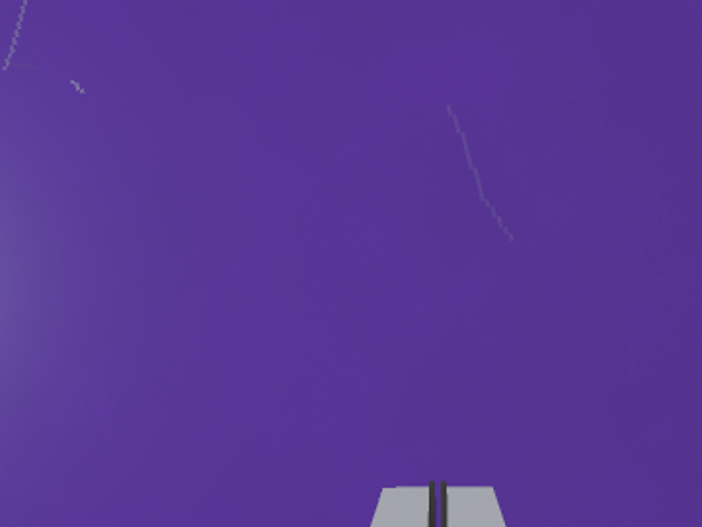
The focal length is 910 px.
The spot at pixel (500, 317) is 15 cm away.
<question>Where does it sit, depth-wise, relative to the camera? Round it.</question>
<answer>15 cm</answer>
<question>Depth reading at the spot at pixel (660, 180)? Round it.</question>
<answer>15 cm</answer>
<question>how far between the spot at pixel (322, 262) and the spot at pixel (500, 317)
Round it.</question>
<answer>3 cm</answer>
